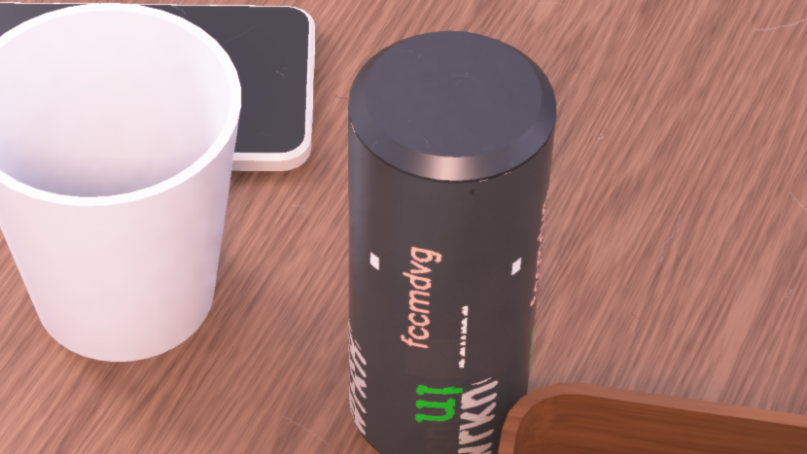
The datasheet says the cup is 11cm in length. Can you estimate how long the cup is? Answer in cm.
11

